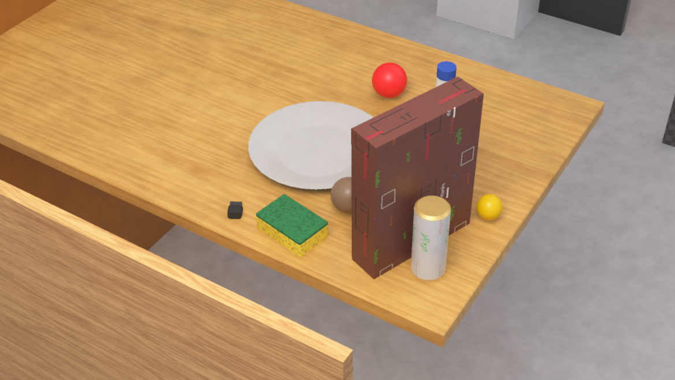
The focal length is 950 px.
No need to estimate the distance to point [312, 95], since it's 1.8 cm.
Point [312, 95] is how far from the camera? I think there's been a mix-up: it looks like 1.81 metres, not 1.8 cm.
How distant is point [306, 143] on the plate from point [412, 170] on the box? roughly 0.38 metres
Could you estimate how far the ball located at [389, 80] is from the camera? roughly 1.76 metres
